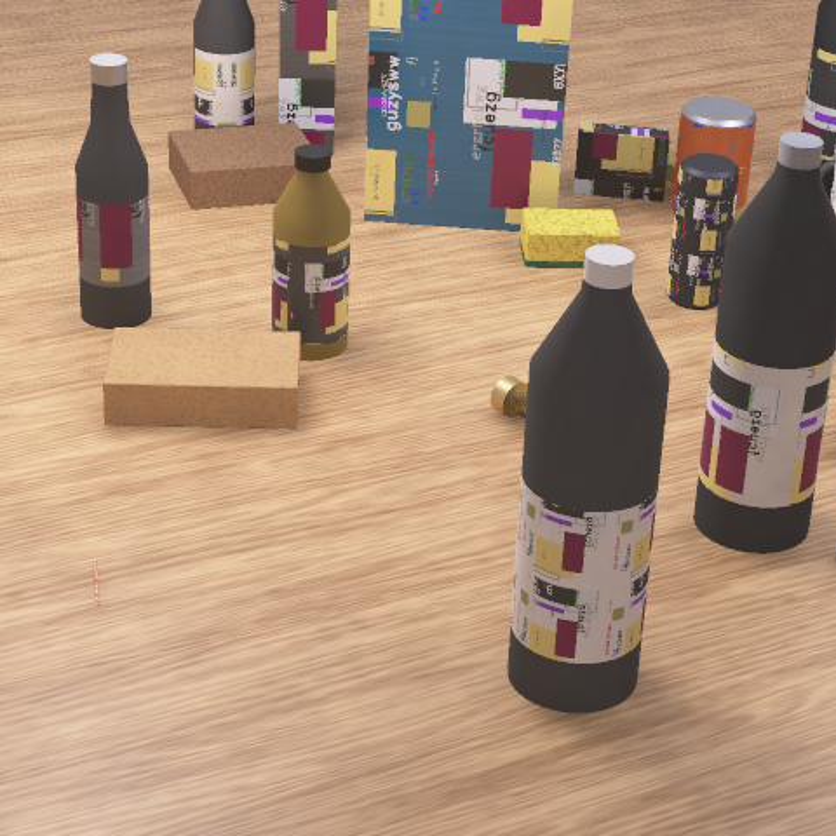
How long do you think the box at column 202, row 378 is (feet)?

about 0.5 feet

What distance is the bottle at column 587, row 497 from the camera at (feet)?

about 4.5 feet

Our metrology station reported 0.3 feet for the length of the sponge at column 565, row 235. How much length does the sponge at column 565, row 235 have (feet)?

0.3 feet

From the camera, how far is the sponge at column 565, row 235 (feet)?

about 6.7 feet

